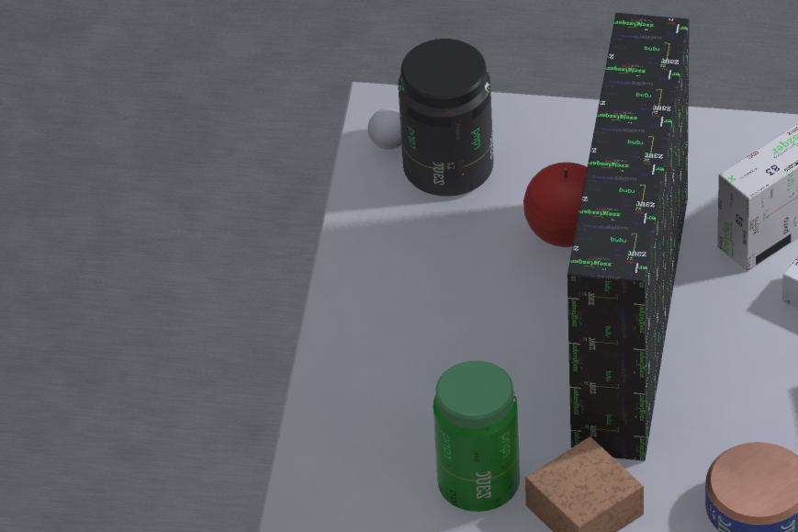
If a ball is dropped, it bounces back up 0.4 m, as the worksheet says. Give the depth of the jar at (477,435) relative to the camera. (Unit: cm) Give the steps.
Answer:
True size ≈ 6.5 cm
Opposite edges: (435, 437), (518, 434)
Size in the image = √((518 - 435)² + (437 - 434)²) = 83 px
Focal length ≈ 4380 px
Depth = focal length · true size / size in the image = 4380 · 6.5 / 83 = 343.0 cm
